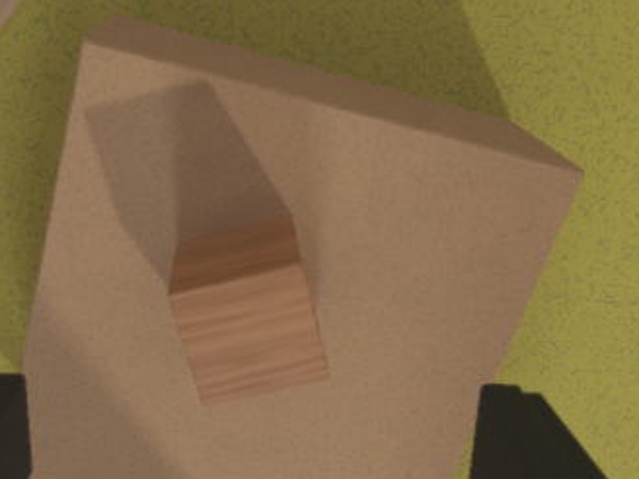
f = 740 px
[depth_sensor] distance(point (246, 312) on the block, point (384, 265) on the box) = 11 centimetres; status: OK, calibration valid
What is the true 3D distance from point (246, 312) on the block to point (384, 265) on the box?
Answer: In the real scene, point (246, 312) on the block and point (384, 265) on the box are separated by 11 centimetres, point to point.
